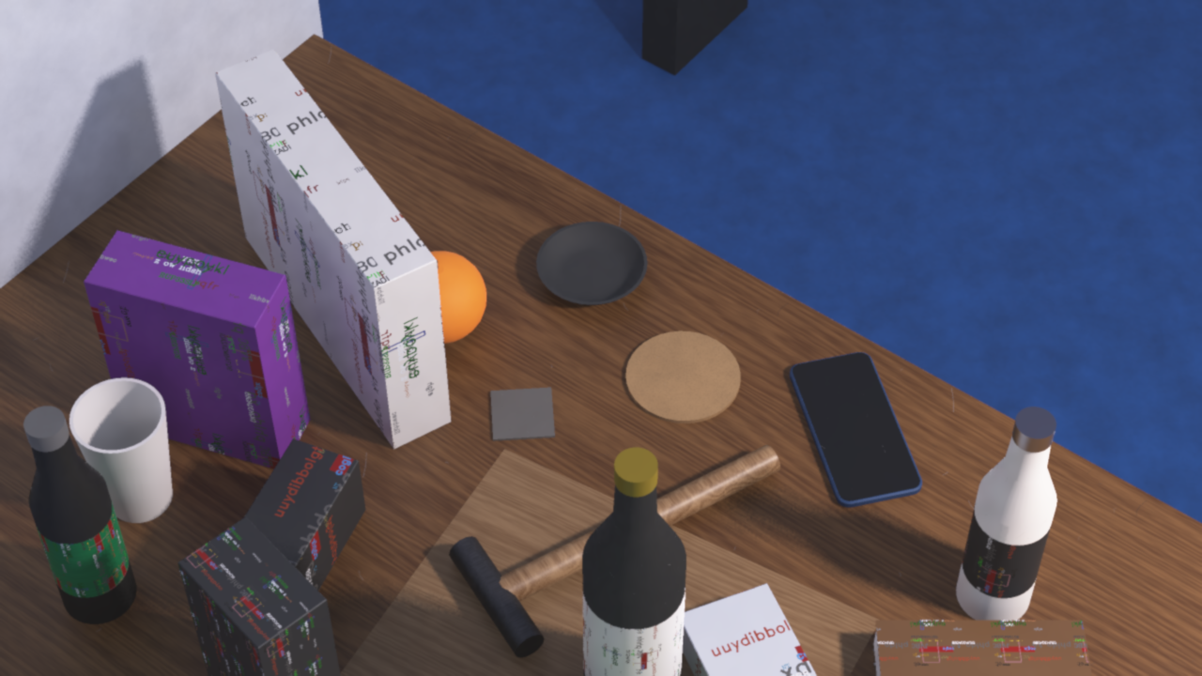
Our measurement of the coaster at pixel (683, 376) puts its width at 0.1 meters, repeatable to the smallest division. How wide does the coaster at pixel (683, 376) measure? 0.1 meters
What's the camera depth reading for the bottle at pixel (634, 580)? It's 1.5 meters away.
